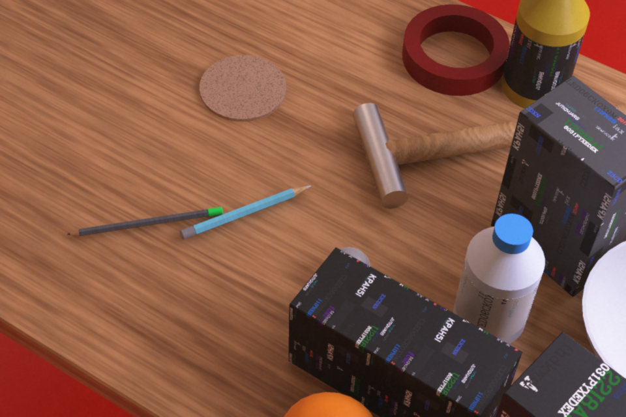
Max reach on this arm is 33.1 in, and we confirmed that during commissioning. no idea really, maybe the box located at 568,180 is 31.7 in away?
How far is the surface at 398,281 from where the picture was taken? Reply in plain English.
Measured from the camera, the surface at 398,281 is 40.1 in away.
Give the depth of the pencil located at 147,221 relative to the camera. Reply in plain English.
Seen from the camera, the pencil located at 147,221 lies at a depth of 41 in.
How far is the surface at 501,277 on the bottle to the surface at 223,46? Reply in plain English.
From the surface at 501,277 on the bottle to the surface at 223,46 it is 17.1 in.
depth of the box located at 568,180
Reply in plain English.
The range from the camera to the box located at 568,180 is 36.4 in.
